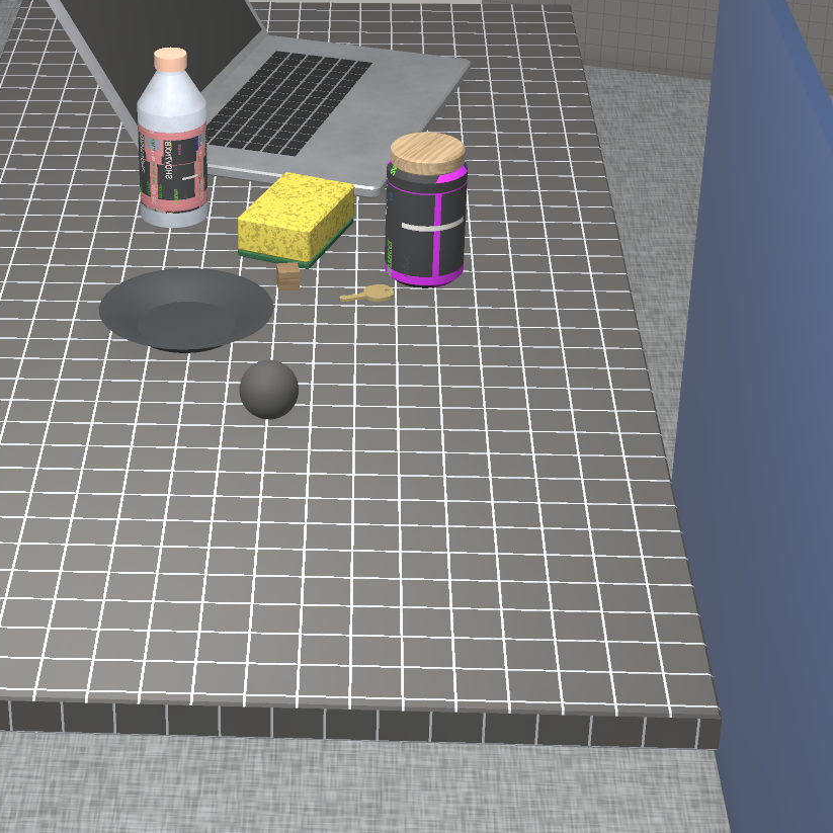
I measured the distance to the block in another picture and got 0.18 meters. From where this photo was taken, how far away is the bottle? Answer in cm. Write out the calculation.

Physical span ~ 6.2 cm
Edge pixels: (139, 138), (205, 136)
Span in pixels = sqrt((205 - 139)**2 + (138 - 136)**2) = 66 px
Focal length ~ 2290 px
Distance = focal length * physical span / span in pixels = 2290 * 6.2 / 66 = 215.1 cm
